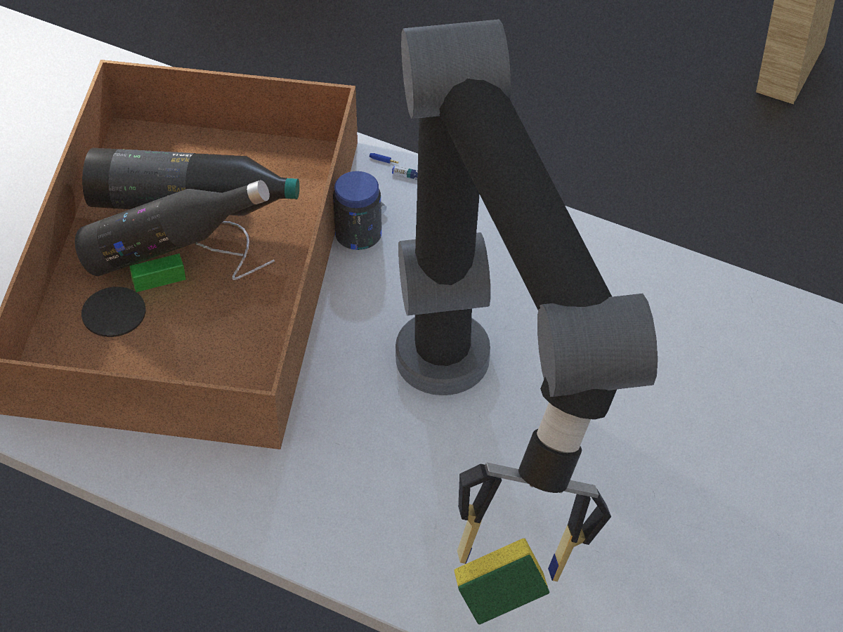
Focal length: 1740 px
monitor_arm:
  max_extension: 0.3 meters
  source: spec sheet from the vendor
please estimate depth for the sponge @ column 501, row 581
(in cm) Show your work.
Actual span ≈ 9.3 cm
Endpoints: (464, 598), (538, 564)
Apparent span = √((538 - 464)² + (598 - 564)²) = 81 px
Depth = focal length × actual span / apparent span = 1740 × 9.3 / 81 = 199.8 cm
